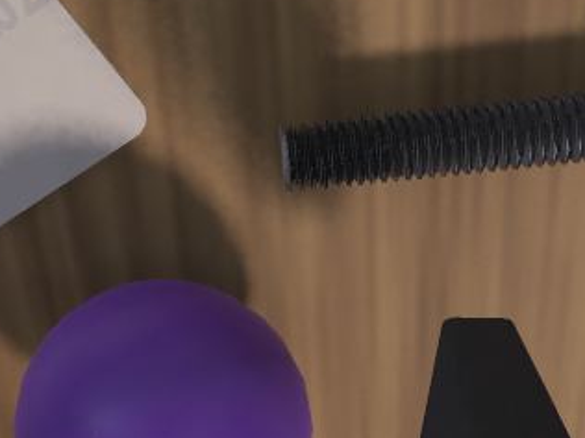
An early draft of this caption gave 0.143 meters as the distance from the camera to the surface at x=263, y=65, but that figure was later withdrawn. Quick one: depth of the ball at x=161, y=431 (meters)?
0.107 meters

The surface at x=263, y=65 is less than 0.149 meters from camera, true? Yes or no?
yes

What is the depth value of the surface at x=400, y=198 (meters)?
0.131 meters

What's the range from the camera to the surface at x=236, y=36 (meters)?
0.118 meters

